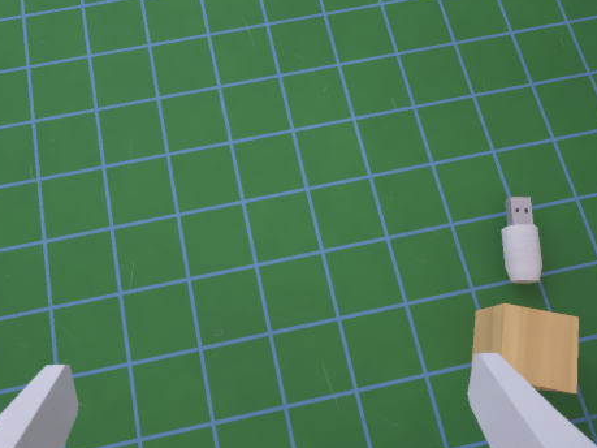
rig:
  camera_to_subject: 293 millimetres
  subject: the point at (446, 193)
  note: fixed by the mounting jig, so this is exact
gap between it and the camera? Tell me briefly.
From what you told me, 293 millimetres.
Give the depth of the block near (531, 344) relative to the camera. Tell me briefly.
That's 238 millimetres.
